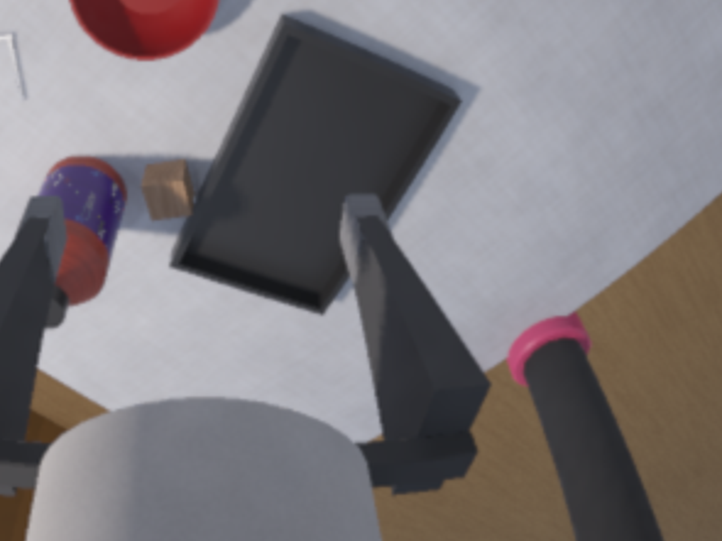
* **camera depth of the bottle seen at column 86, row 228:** 15.3 inches
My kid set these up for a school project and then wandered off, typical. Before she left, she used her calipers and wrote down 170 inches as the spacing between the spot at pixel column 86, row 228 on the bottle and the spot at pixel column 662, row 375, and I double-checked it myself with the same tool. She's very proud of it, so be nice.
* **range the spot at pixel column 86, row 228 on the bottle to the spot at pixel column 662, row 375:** 170 inches
